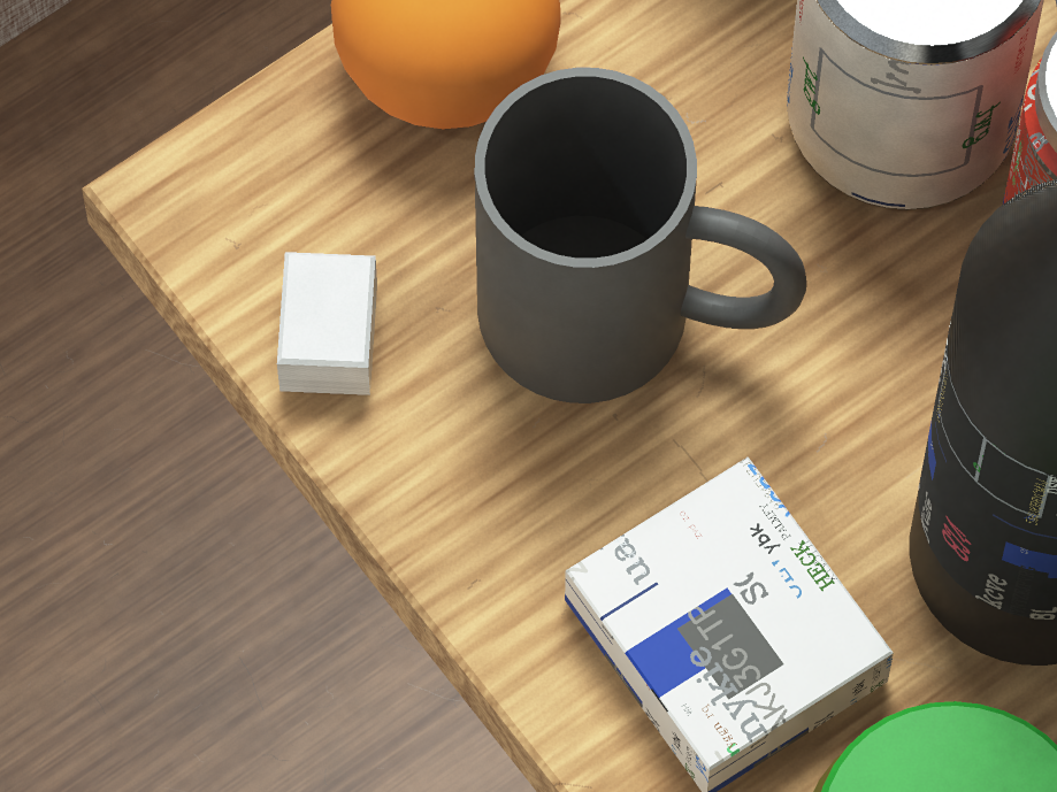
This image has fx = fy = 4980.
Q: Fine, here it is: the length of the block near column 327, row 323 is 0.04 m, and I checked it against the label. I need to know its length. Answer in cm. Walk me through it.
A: Real size ≈ 4.0 cm, as given
No estimate is needed, so the answer is 4.0 cm.
